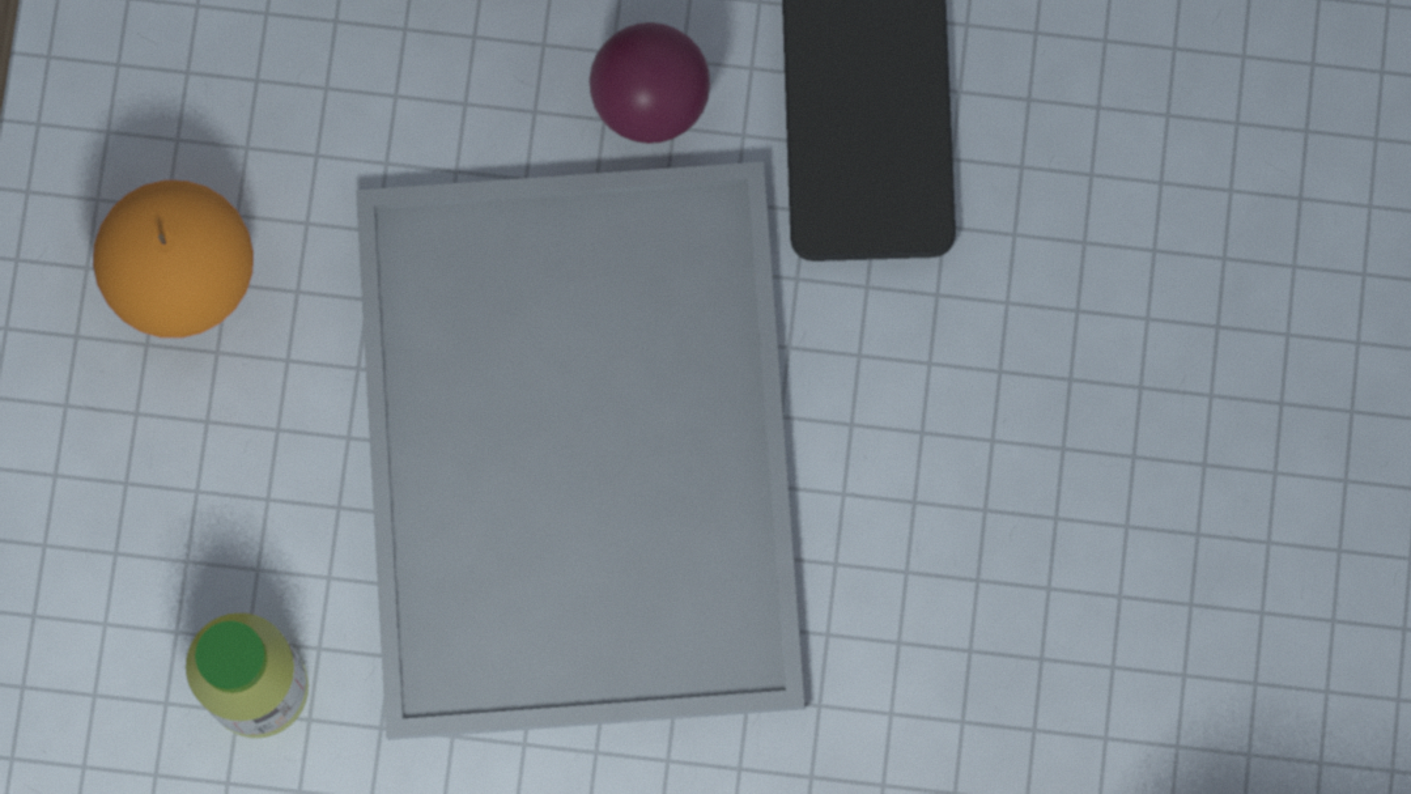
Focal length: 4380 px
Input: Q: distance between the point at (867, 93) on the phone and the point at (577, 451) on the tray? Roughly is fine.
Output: 0.2 meters.
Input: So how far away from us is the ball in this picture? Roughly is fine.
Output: 2 meters.
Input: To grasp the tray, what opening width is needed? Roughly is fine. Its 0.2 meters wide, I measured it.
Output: 0.2 meters.
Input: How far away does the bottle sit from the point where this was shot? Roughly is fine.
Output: 2 meters.
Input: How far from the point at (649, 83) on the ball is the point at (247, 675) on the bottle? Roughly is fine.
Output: 0.3 meters.
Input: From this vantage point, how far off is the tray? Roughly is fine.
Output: 2.1 meters.
